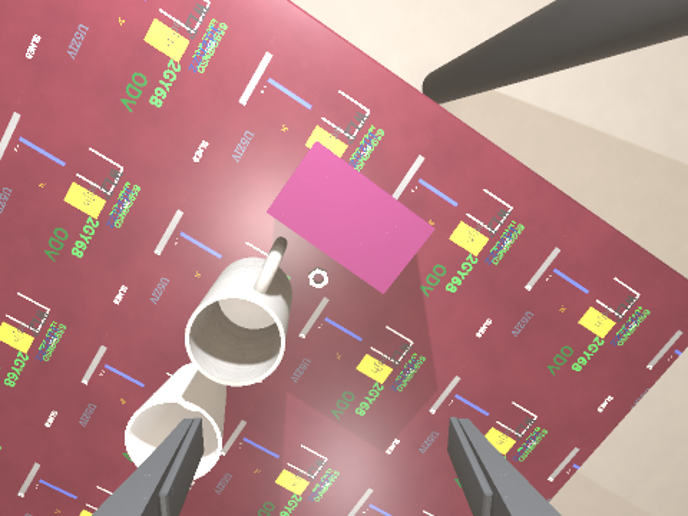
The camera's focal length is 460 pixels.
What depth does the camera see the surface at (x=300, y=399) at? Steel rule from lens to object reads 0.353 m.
0.353 m

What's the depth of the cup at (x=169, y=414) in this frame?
0.33 m

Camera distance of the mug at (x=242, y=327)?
0.332 m

